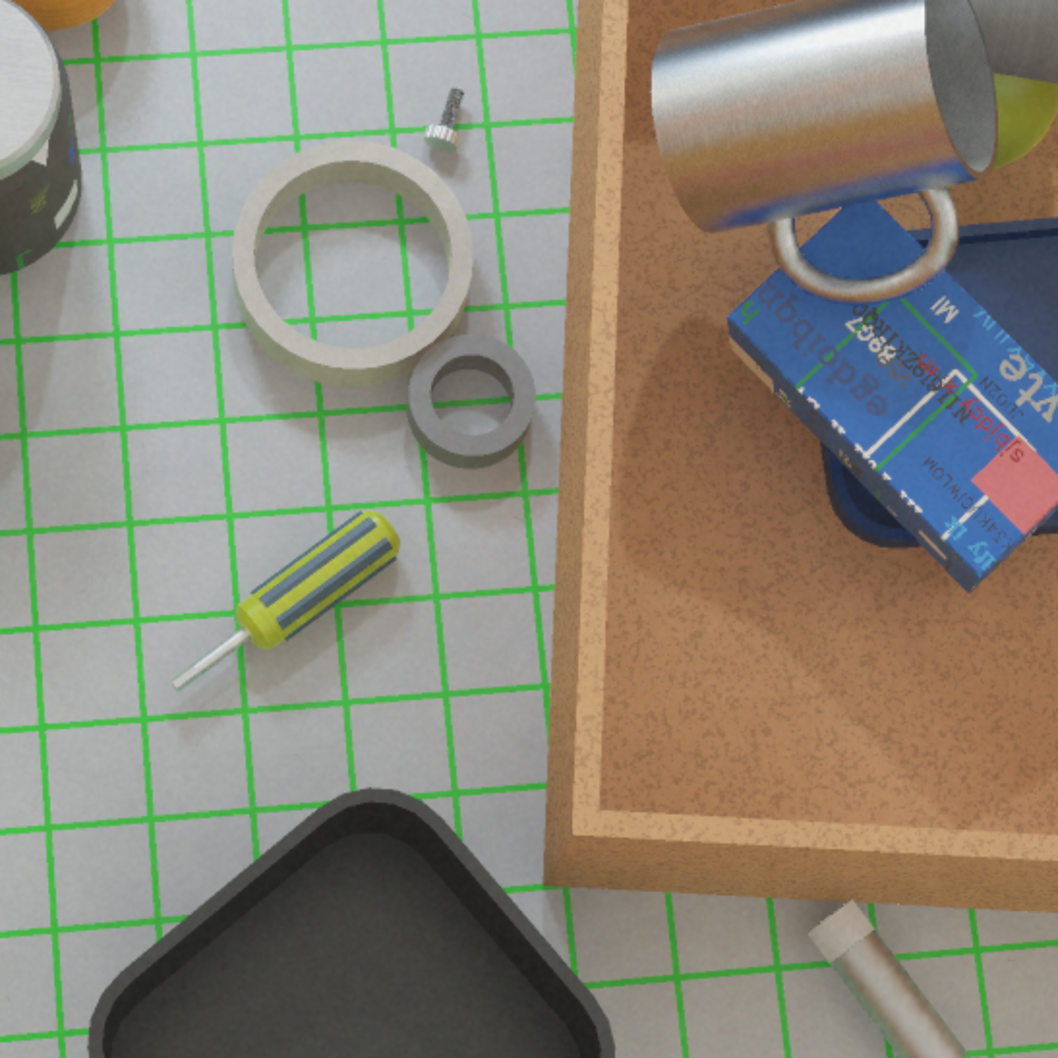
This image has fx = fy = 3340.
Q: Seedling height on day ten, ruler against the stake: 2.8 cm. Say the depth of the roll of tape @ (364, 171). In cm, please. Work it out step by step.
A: Real size ≈ 9.1 cm
Edges: (233, 264), (470, 264)
Size in pixels = 470 − 233 = 237 px
Depth = focal length × real size / size in pixels = 3340 × 9.1 / 237 = 128.2 cm
